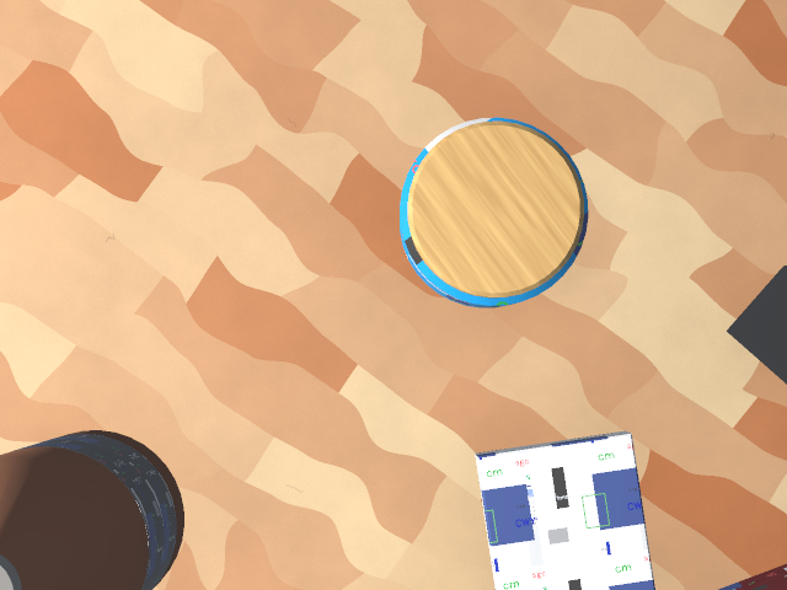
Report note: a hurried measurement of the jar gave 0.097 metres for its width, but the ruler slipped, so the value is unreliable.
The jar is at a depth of 0.956 metres.
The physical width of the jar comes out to 0.084 metres.
